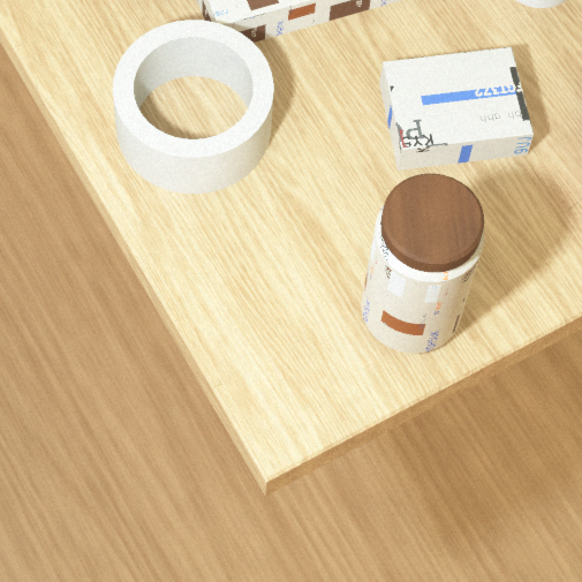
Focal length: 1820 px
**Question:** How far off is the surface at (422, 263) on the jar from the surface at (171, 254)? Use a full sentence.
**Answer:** The 3D distance between the surface at (422, 263) on the jar and the surface at (171, 254) comes to 7.9 in.

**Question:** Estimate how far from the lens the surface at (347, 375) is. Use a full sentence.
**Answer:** The z-distance from the camera to the surface at (347, 375) is 44.1 in.

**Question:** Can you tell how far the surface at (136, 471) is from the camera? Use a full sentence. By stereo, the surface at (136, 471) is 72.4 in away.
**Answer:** In camera coordinates, the surface at (136, 471) has a depth of 72.4 in.

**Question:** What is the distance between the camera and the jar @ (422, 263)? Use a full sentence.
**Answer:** The distance between the lens and the jar @ (422, 263) is 39.9 in.

